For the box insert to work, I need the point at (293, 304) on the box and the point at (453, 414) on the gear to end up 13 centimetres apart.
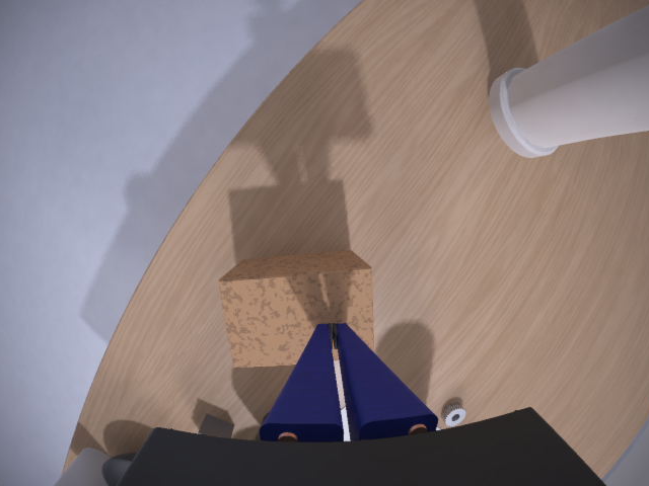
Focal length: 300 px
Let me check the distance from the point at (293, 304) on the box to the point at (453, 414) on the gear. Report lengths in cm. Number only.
22.7

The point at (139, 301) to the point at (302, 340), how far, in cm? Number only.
16.6

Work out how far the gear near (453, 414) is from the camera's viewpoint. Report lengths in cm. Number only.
25.1

